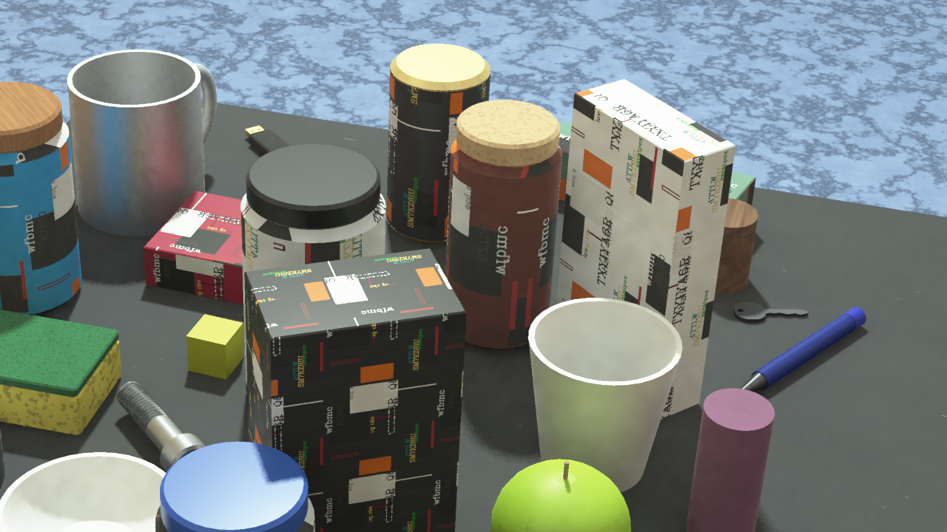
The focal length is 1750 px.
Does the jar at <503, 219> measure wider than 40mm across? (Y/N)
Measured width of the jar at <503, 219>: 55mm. Y
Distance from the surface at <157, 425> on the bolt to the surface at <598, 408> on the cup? 210mm
